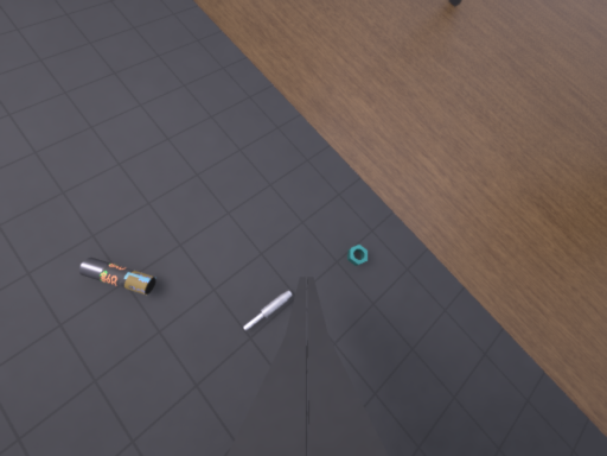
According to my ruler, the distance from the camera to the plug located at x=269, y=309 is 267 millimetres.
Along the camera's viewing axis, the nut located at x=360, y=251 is 307 millimetres out.
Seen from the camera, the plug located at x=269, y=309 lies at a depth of 267 millimetres.
